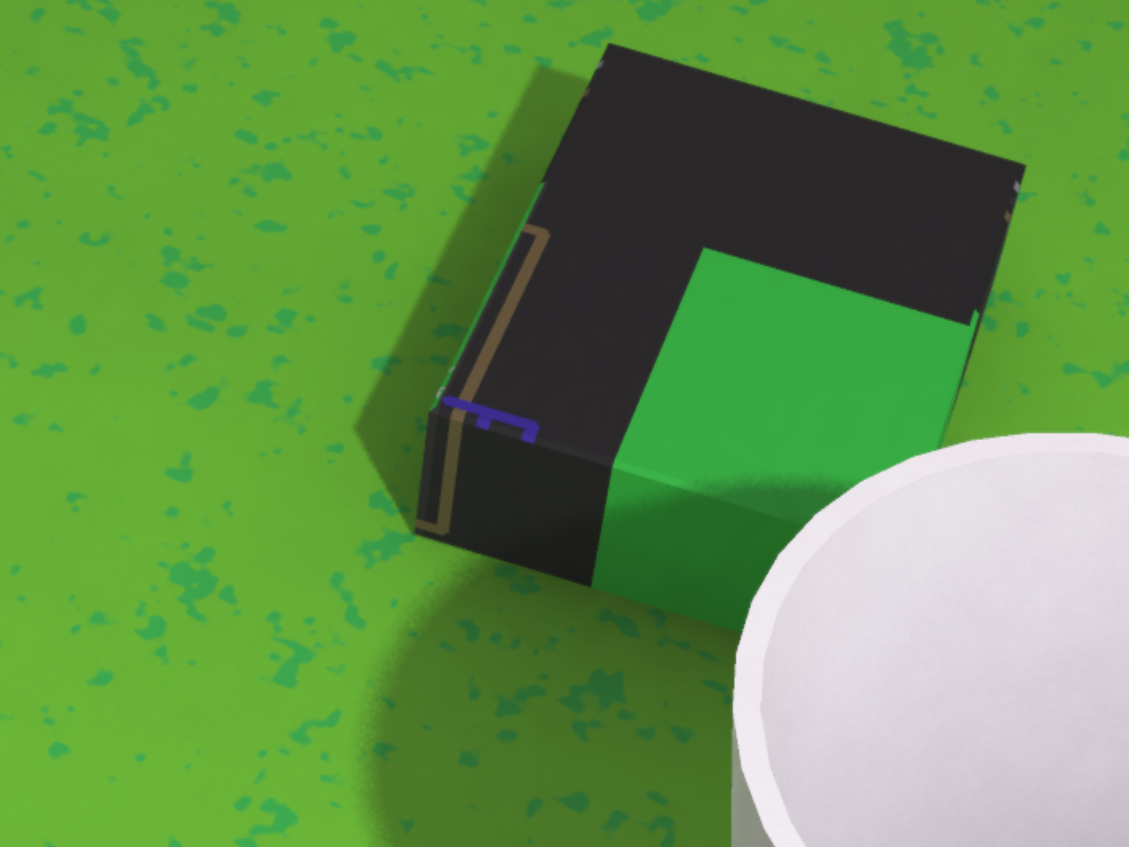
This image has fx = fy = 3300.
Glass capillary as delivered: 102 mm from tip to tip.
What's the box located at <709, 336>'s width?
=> Around 71 mm across.
